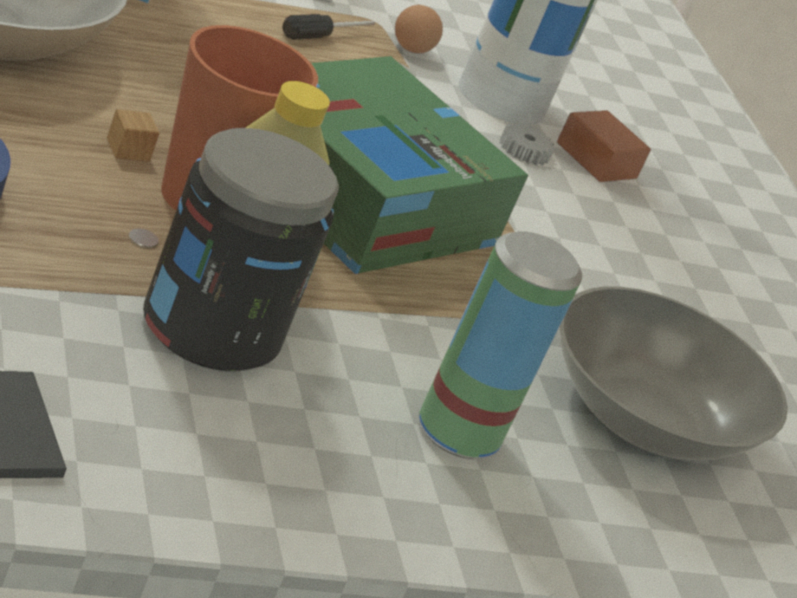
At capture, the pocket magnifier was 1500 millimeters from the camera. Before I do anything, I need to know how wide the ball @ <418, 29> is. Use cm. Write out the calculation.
Depth: about 151.8 cm
Opposite edges: (397, 18), (440, 39)
Apparent span = sqrt((440 - 397)^2 + (39 - 18)^2) = 48 px
Focal length: about 1870 px
True span = depth * apparent span / focal length = 151.8 * 48 / 1870 = 3.9 cm
